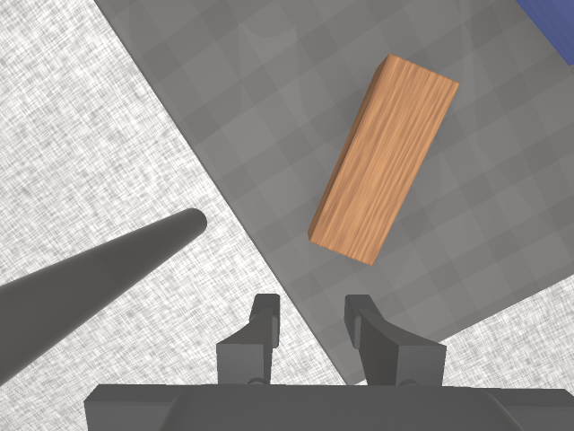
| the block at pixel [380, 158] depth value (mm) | 134 |
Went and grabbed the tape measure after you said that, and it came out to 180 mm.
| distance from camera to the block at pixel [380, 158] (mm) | 180 |
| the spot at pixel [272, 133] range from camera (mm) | 207 |
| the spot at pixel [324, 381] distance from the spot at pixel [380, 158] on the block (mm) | 1336 |
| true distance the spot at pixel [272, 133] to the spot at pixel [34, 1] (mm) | 1386 |
